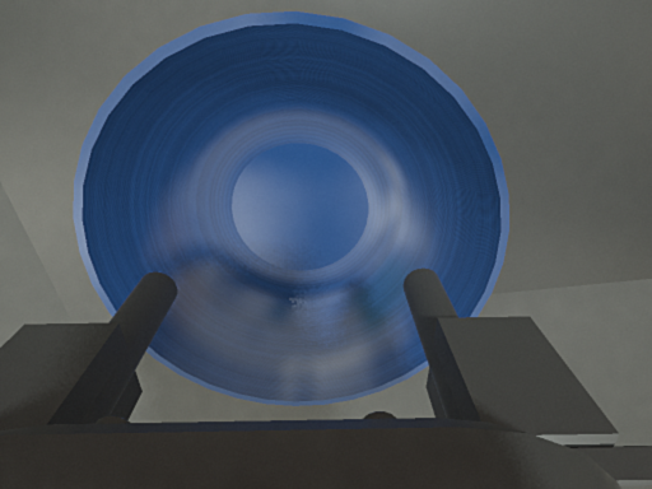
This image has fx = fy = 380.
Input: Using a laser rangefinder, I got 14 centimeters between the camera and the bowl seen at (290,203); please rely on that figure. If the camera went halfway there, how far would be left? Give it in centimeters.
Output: Going by the figure you gave, it's 7 centimeters.
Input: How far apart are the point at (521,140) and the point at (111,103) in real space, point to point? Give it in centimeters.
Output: I get 12.8 centimeters.
